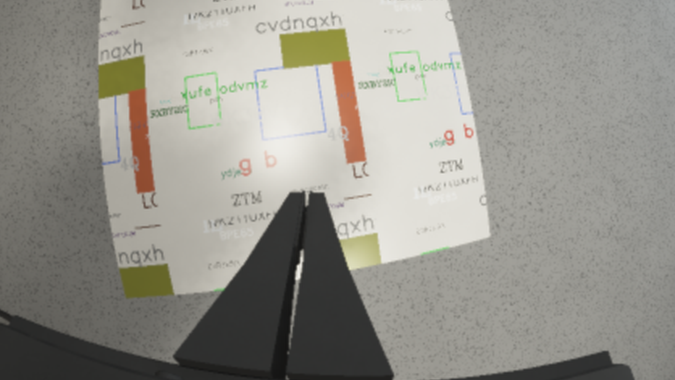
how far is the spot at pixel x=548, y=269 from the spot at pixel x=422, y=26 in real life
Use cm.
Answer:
17.5 cm
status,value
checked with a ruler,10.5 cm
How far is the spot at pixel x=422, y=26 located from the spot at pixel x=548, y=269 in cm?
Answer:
10.5 cm
